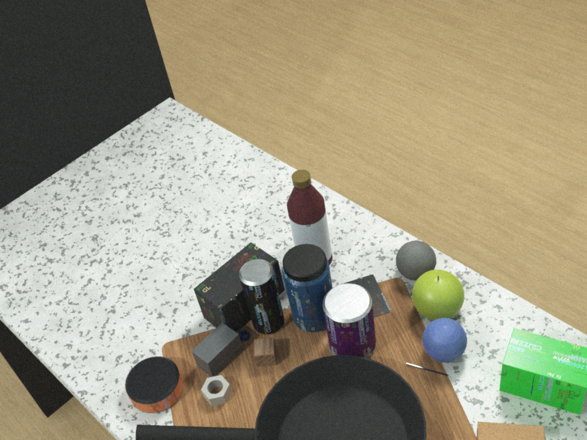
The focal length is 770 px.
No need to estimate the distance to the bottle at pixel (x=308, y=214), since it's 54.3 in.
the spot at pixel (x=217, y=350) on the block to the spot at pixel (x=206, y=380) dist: 2.2 in
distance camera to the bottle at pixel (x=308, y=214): 54.3 in
